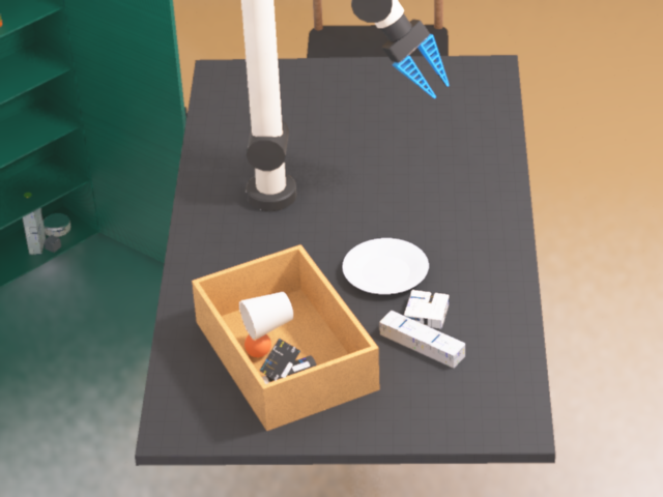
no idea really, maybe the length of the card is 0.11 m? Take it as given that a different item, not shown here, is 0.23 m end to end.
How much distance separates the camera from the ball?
3.82 m.
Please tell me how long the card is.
0.08 m.
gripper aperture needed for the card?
0.05 m.
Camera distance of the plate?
4.08 m.
